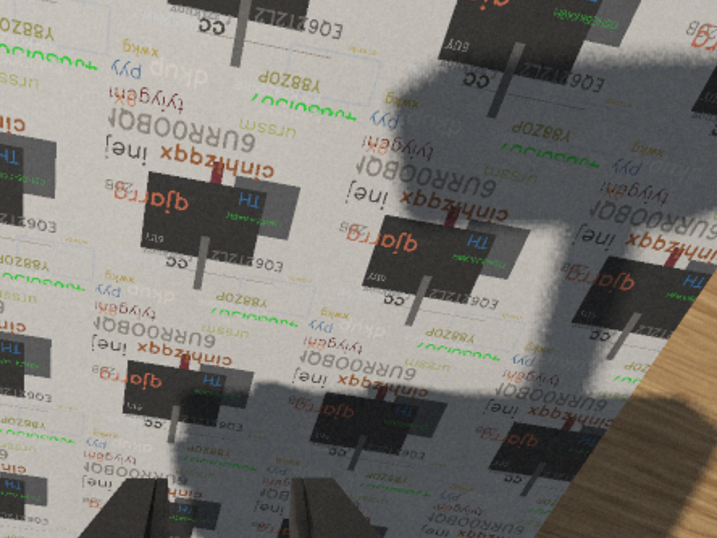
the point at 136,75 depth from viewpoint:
13.2 cm.
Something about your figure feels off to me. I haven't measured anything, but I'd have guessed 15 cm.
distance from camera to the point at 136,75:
13.2 cm.
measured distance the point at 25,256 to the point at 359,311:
8.3 cm.
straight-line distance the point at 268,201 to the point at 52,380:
7.9 cm.
